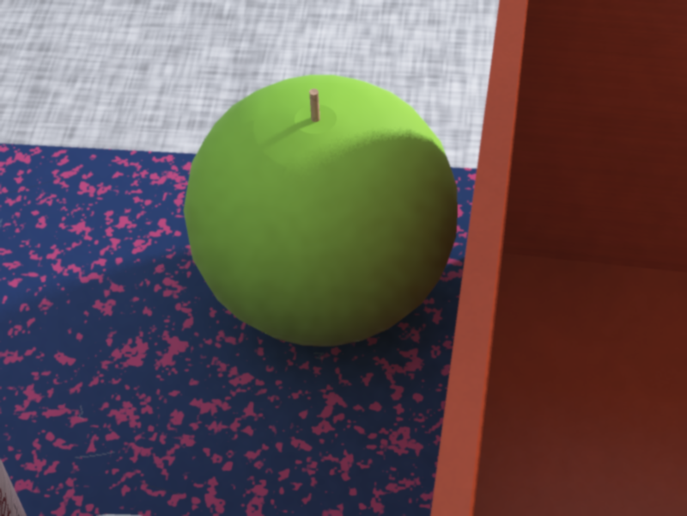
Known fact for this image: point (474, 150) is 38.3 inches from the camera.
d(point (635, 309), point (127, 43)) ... 33.2 inches.
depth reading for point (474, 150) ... 38.3 inches.
